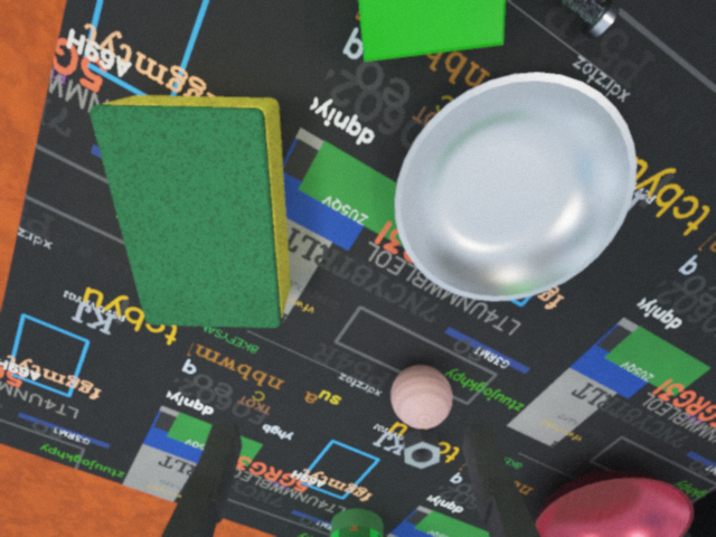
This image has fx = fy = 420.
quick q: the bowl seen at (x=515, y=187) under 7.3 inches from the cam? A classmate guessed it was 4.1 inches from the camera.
No

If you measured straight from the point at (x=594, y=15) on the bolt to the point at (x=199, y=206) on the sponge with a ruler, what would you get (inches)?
That's roughly 7.6 inches.

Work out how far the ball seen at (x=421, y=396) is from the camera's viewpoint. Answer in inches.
Looks like 10.2 inches.

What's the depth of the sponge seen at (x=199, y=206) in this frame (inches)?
It's 7.7 inches away.

